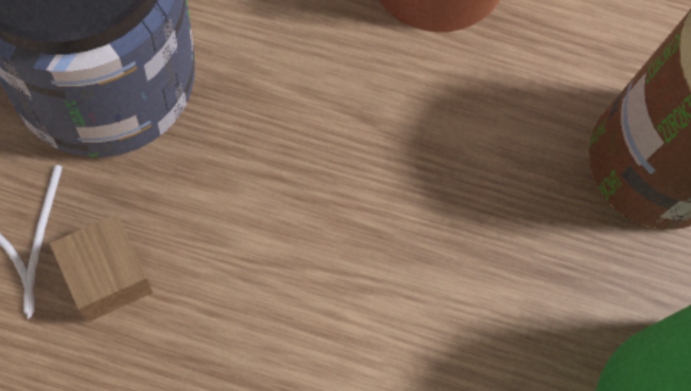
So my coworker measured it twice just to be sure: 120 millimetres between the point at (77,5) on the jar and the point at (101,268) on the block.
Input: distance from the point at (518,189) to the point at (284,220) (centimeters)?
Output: Around 10.8 centimeters
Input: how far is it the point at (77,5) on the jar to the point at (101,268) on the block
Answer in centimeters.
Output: 12 centimeters
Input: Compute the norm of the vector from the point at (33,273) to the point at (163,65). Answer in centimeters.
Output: Around 11.5 centimeters
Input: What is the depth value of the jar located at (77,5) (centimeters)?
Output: Around 39.5 centimeters
